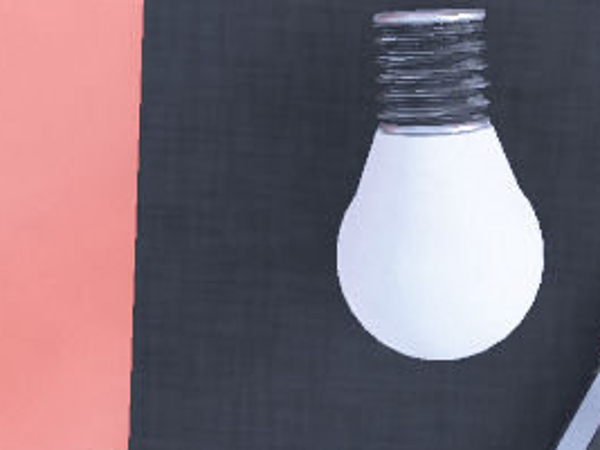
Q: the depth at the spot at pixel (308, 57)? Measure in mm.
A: 249
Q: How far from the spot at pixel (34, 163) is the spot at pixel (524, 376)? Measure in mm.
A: 134
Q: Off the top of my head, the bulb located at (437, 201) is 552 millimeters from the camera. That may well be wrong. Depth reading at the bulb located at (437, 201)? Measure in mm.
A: 211
